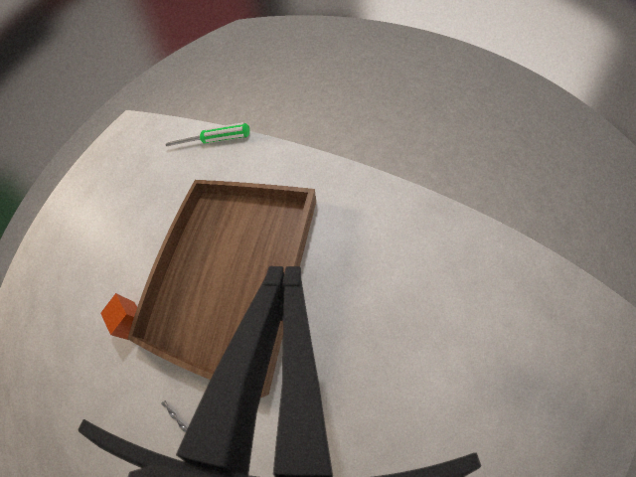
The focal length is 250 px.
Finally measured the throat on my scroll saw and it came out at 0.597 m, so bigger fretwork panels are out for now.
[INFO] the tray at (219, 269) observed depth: 0.223 m
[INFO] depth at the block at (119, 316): 0.177 m
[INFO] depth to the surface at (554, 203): 1.148 m
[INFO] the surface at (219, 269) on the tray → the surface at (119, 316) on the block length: 0.112 m
